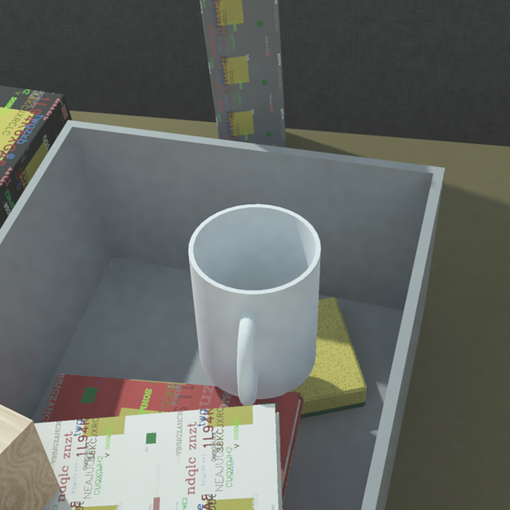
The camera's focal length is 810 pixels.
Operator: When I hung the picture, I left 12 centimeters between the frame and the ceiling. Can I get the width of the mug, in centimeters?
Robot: 8.3 centimeters
